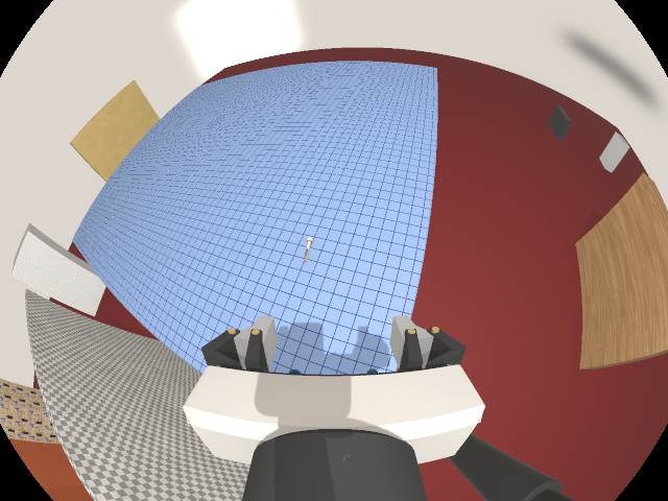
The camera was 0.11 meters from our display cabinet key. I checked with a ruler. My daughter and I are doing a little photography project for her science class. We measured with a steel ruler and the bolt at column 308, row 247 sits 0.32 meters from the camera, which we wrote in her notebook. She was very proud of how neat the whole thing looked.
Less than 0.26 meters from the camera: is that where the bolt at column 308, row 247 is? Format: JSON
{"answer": false}

